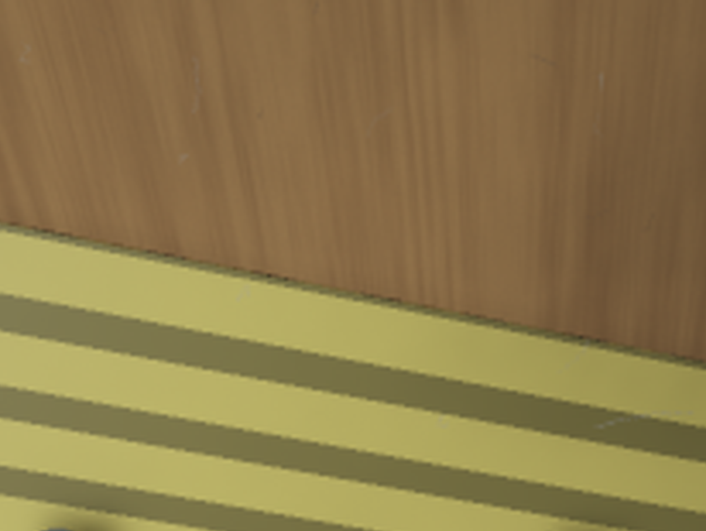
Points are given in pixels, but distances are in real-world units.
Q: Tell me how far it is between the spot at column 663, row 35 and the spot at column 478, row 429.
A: They're about 0.072 m apart.
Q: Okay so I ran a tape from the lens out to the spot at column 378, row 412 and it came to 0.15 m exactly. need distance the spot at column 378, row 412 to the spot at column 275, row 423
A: It comes to 0.02 m.
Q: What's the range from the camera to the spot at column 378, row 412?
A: That's 0.15 m.
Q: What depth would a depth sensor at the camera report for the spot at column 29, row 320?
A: 0.136 m from the camera.
